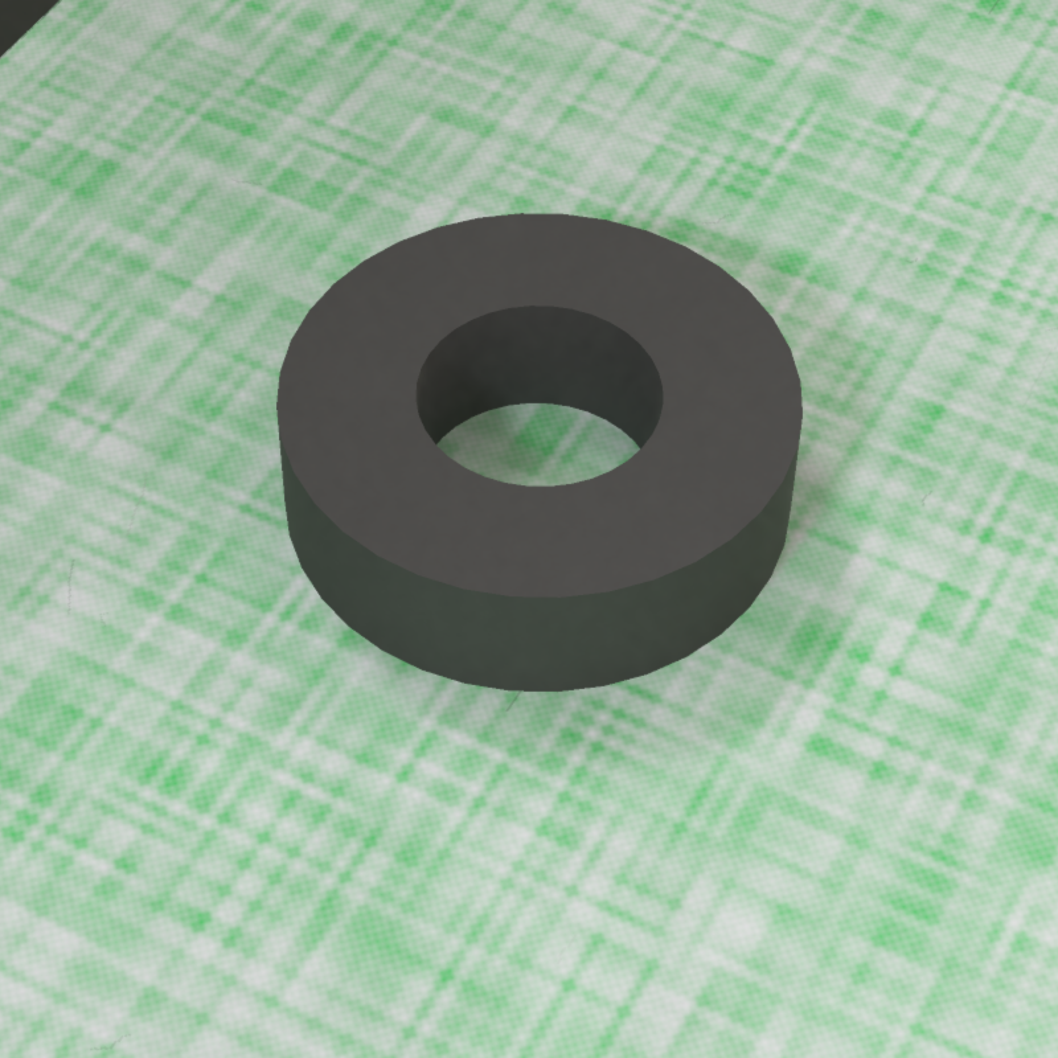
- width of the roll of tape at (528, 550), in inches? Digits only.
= 2.6
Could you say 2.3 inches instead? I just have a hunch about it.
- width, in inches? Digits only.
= 2.6
